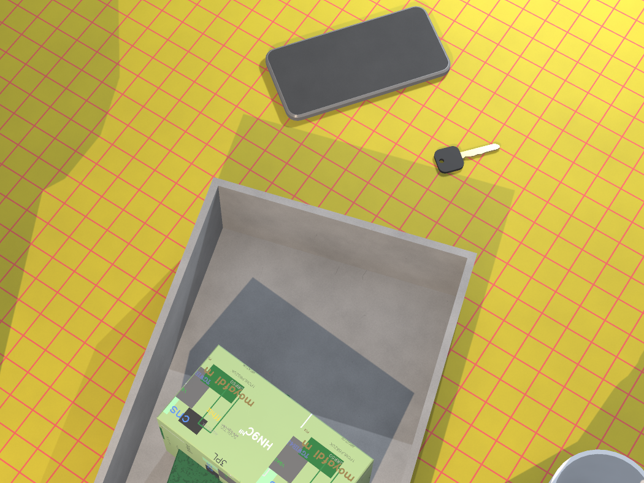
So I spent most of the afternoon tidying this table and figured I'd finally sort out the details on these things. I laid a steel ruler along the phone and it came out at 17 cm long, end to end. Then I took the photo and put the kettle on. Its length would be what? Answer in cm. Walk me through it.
Actual span = 17.0 cm (your figure)
There's nothing to calculate: the length is 17.0 cm.
